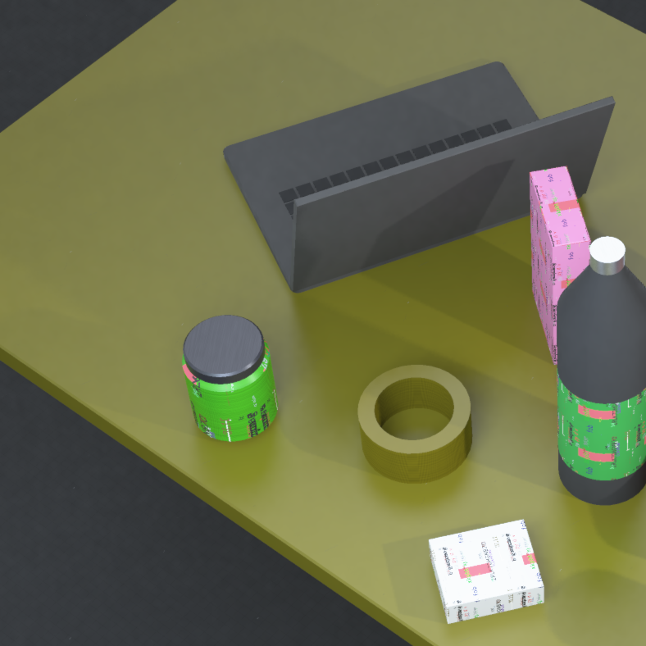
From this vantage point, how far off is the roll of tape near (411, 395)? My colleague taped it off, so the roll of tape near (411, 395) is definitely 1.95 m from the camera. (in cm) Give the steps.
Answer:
Depth = 195.0 cm (as stated)
So the depth is 195.0 cm.
